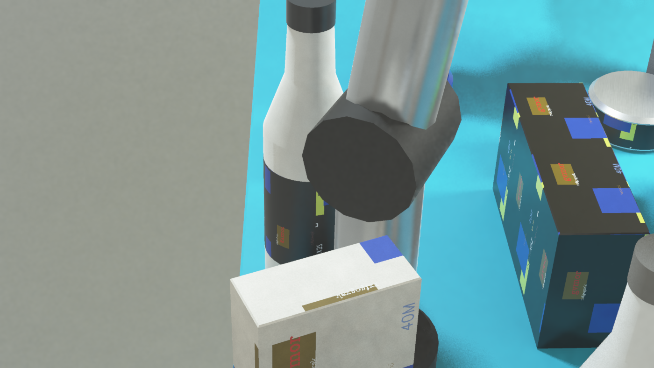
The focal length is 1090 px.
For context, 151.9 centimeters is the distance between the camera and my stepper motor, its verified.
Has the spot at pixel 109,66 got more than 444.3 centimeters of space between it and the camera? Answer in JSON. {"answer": false}
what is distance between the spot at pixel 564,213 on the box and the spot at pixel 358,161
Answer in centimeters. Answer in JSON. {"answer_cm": 18.2}
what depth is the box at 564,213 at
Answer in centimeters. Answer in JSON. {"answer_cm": 69.9}
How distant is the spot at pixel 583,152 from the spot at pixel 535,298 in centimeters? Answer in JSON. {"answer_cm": 10.6}
